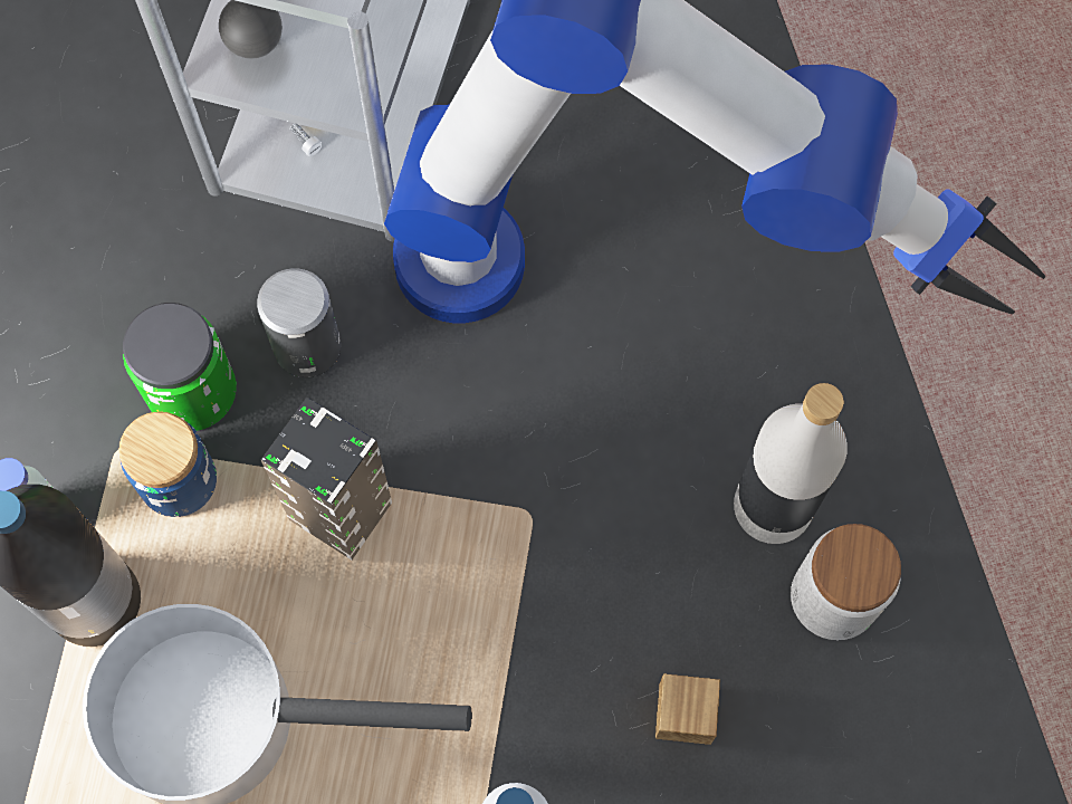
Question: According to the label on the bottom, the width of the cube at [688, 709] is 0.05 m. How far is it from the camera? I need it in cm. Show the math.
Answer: True span ≈ 5.0 cm (from the question)
Edge pixels: (657, 707), (717, 711)
Span in the image = sqrt((717 - 657)^2 + (711 - 707)^2) = 60 px
Focal length ≈ 1760 px
Distance = focal length * true span / span in the image = 1760 * 5.0 / 60 = 146.7 cm
